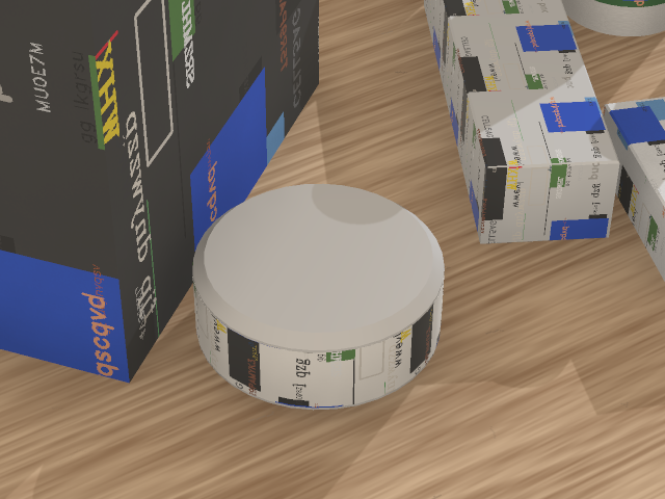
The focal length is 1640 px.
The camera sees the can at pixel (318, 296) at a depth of 0.536m.
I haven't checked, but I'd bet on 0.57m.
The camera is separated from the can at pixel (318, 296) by 0.536m.
